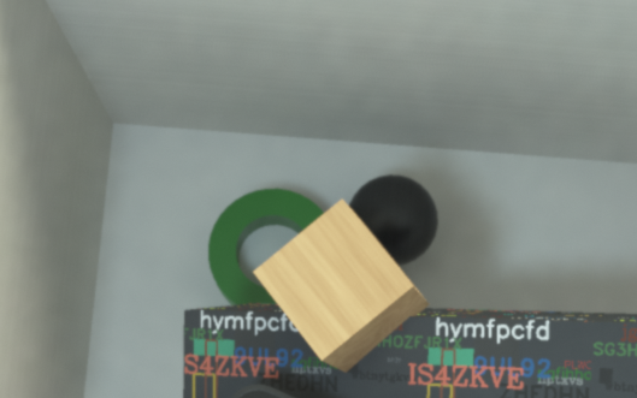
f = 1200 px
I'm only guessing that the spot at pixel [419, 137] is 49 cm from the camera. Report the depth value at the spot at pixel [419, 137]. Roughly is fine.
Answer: 53 cm
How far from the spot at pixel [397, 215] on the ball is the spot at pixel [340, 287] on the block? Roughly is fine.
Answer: 14 cm
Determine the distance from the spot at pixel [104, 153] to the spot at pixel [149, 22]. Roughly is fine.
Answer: 12 cm
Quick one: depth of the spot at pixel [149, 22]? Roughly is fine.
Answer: 43 cm
